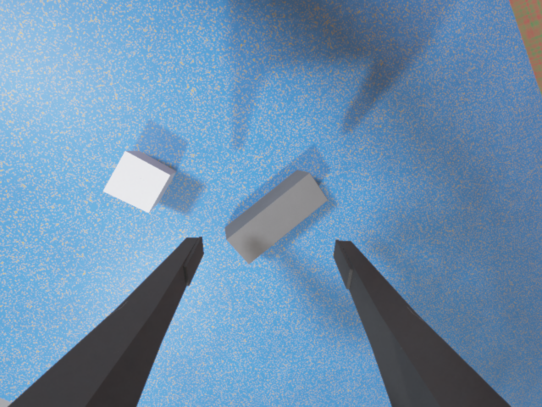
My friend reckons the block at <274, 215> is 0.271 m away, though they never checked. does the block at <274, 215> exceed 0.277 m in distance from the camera no
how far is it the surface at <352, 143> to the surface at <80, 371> about 0.243 m
